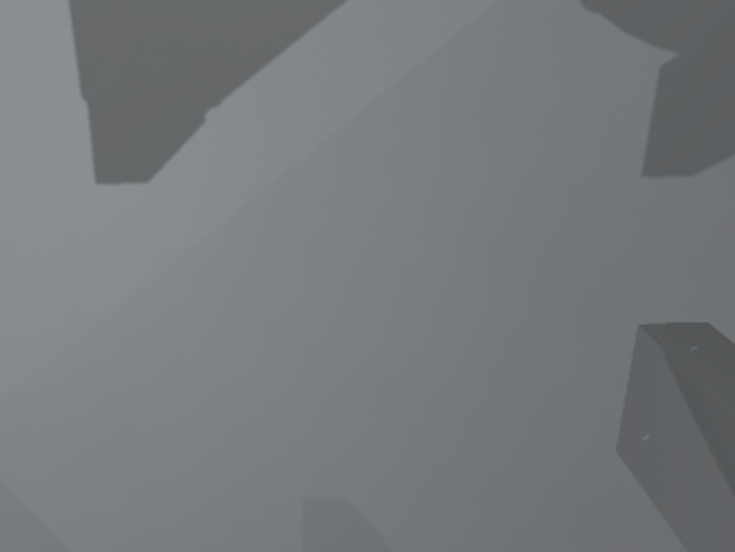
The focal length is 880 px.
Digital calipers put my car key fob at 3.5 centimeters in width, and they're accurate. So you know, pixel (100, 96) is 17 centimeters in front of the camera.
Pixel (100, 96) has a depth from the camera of 17 centimeters.
